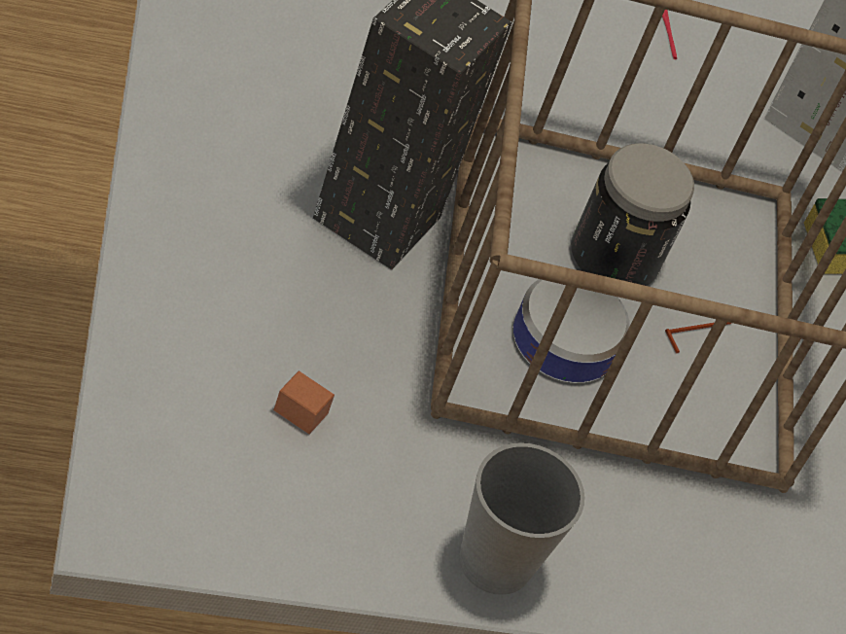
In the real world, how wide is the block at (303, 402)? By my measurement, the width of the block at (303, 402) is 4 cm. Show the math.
Real span = 4.0 cm (as stated)
Answer: 4.0 cm
